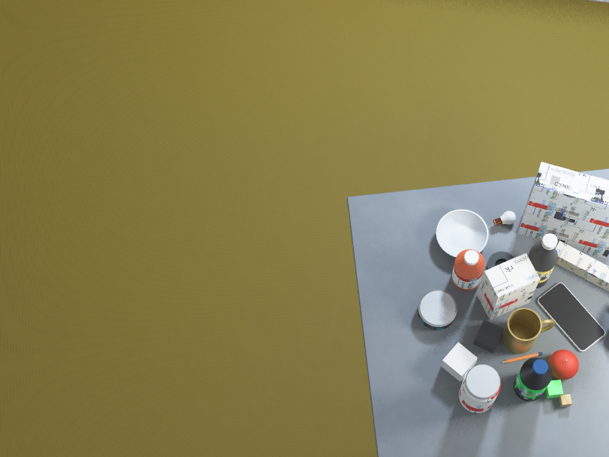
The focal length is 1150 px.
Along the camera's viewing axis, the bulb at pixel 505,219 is 8.5 feet out.
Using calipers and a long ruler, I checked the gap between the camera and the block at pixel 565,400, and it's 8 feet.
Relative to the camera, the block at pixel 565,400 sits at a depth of 8 feet.
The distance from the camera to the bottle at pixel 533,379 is 7.6 feet.
